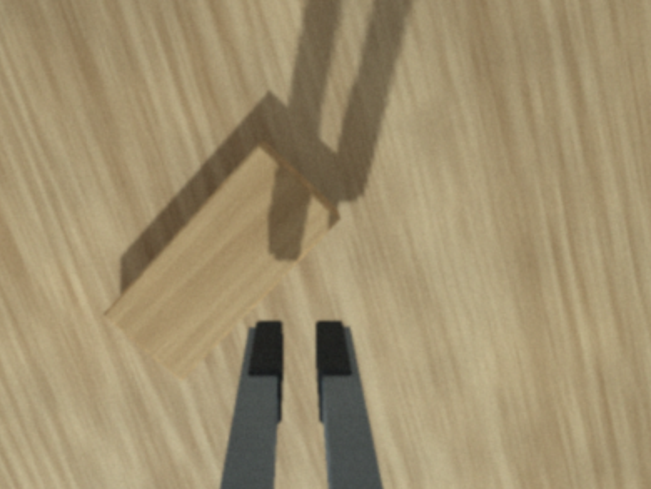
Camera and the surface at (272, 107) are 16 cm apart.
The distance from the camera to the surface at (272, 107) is 16 cm.
